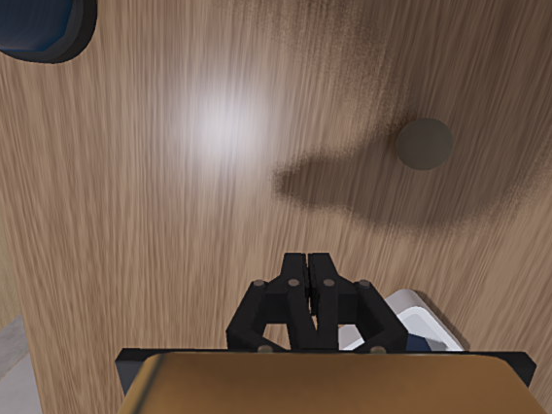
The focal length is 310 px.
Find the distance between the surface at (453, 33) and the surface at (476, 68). 3.3 centimeters.
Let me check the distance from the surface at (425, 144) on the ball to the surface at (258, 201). 14.2 centimeters.
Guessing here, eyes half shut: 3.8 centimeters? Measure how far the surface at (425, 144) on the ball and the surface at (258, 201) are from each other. 14.2 centimeters.
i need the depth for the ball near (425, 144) 21.5 centimeters.
